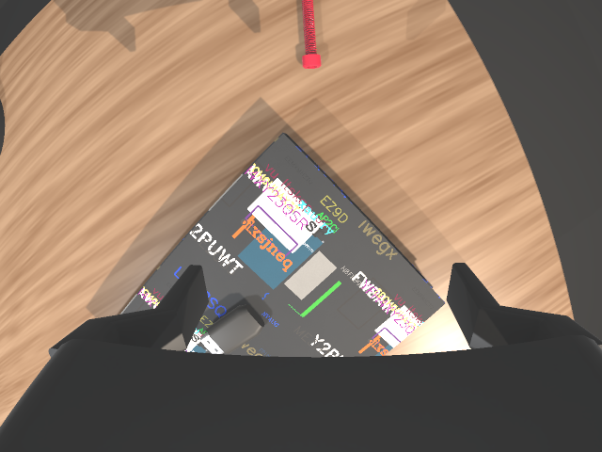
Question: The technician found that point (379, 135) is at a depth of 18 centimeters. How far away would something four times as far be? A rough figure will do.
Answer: 72 centimeters.

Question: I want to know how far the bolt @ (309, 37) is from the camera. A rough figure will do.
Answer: Roughly 16 centimeters.

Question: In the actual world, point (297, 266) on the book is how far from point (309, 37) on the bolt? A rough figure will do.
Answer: Roughly 12 centimeters.

